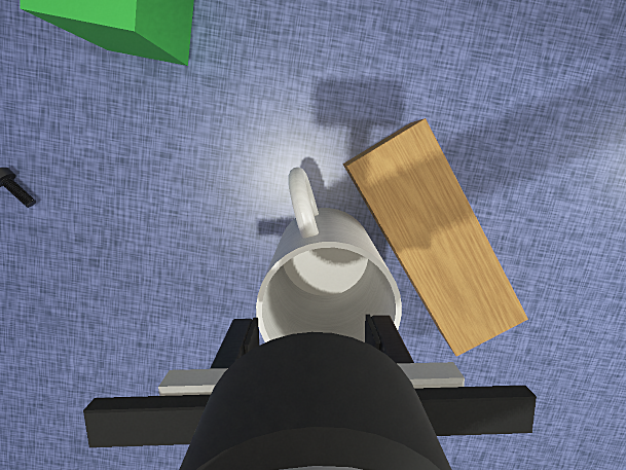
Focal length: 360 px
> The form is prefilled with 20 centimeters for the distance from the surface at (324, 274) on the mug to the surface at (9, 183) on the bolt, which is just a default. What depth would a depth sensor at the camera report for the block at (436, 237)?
~24.8 centimeters
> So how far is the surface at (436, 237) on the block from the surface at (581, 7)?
~19.2 centimeters
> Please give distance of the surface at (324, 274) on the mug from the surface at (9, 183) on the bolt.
~24.6 centimeters
